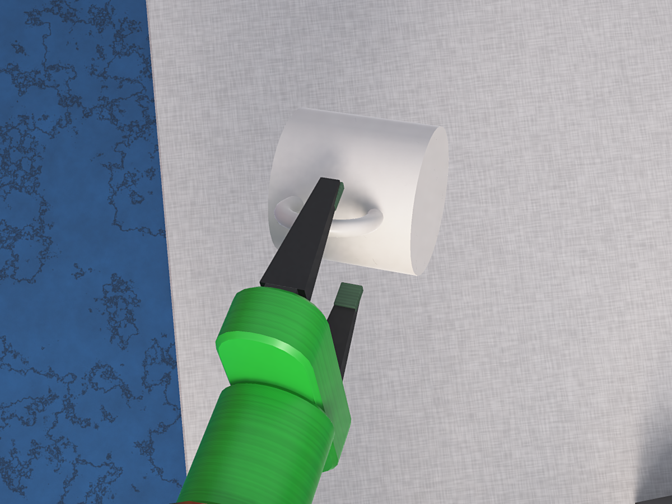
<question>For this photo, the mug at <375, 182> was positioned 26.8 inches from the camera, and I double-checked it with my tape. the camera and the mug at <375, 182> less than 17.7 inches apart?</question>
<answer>No.</answer>
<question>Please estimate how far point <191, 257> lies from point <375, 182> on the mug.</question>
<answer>16.5 inches.</answer>
